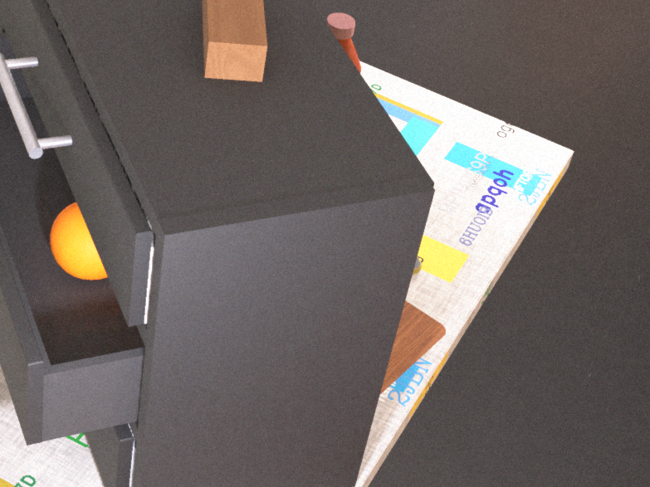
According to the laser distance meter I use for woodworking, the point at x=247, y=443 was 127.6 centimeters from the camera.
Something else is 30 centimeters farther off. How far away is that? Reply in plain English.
That comes to 157.6 centimeters.
